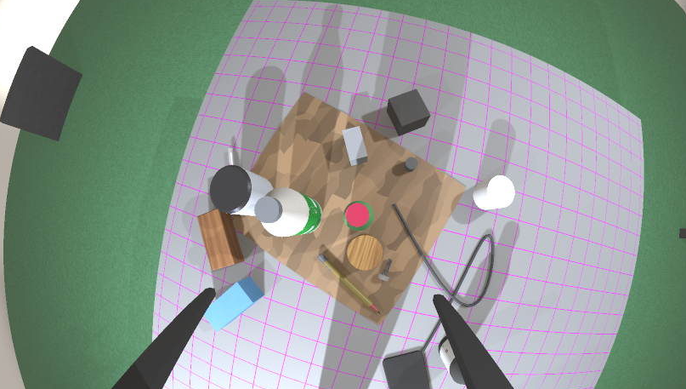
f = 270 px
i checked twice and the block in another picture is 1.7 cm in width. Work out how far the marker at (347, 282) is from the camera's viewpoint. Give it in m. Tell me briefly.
About 0.45 m.
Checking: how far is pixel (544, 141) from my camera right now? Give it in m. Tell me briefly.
0.453 m or so.
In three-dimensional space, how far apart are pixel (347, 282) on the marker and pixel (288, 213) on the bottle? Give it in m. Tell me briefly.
I'd say 0.193 m.
